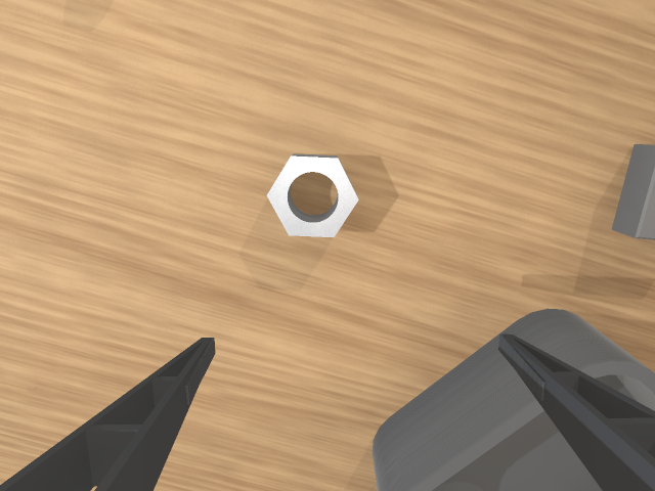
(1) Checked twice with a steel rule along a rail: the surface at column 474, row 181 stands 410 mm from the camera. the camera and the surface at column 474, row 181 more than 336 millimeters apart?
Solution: Yes
